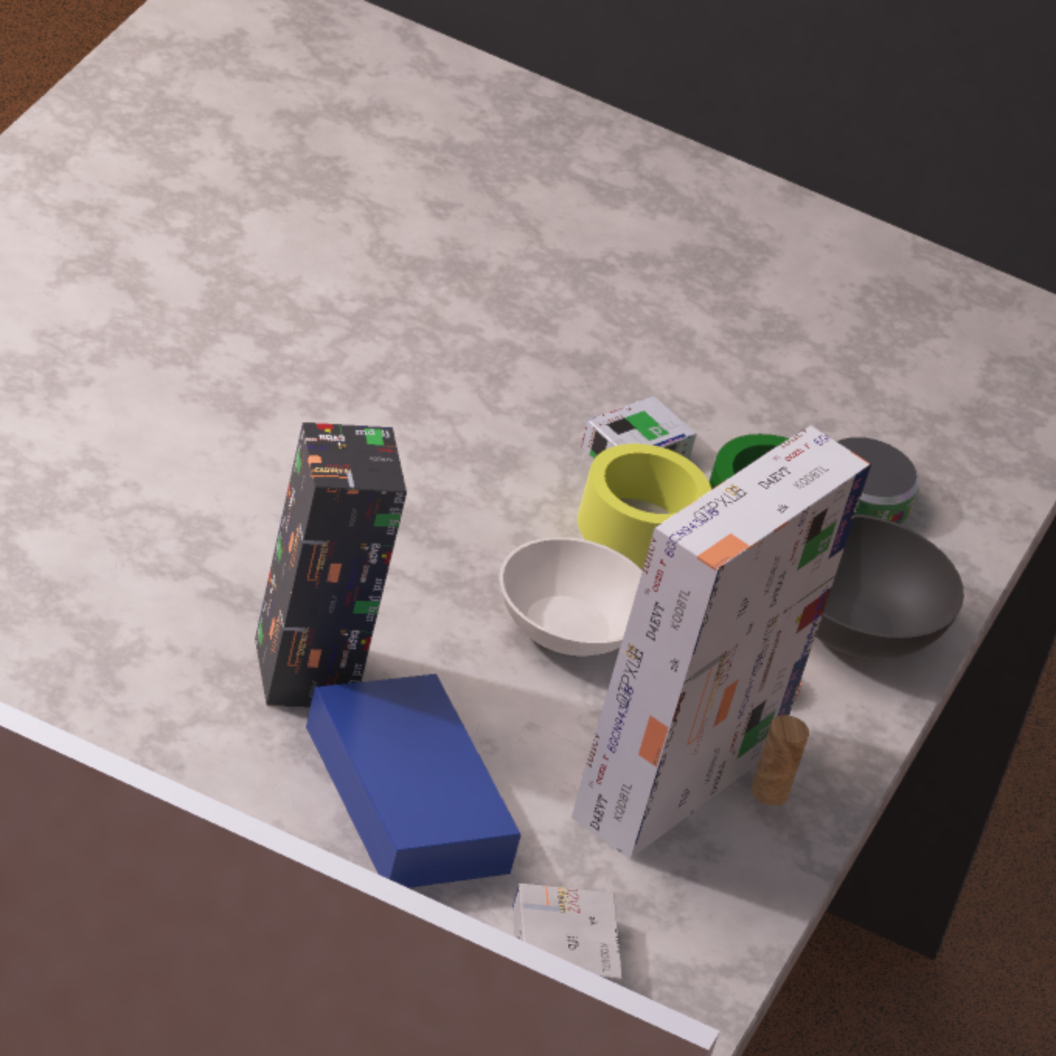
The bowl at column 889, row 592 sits 347 centimetres from the camera.
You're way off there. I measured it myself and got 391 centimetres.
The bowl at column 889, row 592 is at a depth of 391 centimetres.
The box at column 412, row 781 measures 12 centimetres across.
